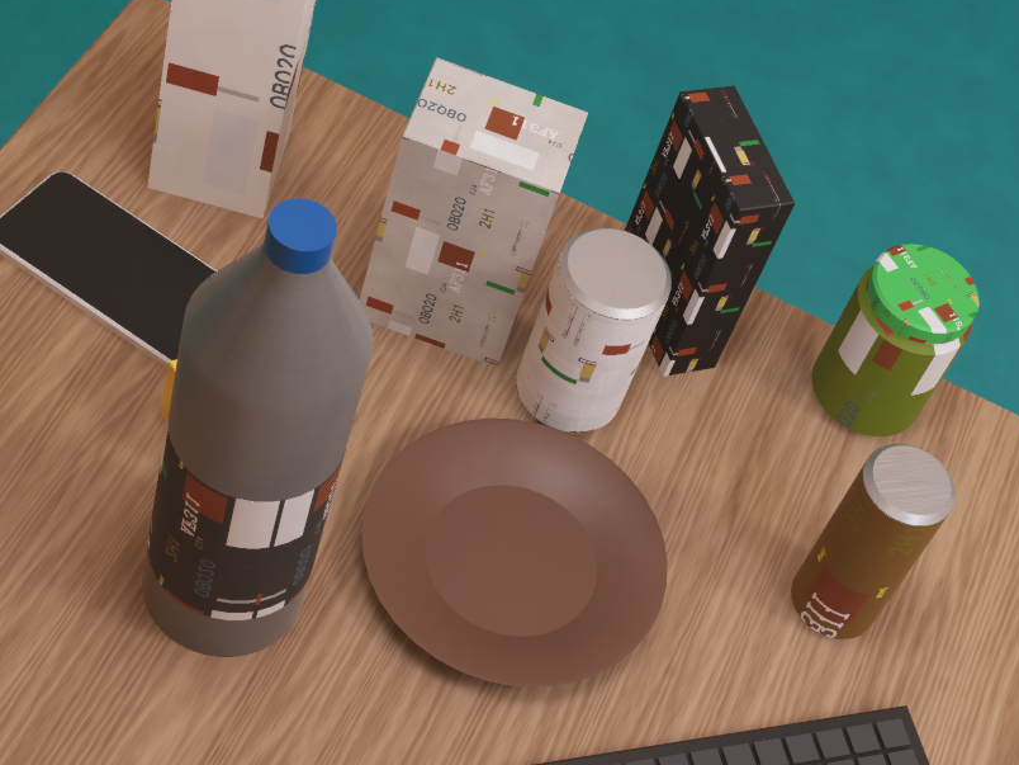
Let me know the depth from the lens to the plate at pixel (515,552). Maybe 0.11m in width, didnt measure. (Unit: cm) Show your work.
True span ≈ 17.6 cm
Edge pixels: (375, 482), (652, 621)
Apparent span = √((652 − 375)² + (621 − 482)²) = 310 px
Focal length ≈ 2170 px
Depth = focal length × true span / apparent span = 2170 × 17.6 / 310 = 123.2 cm
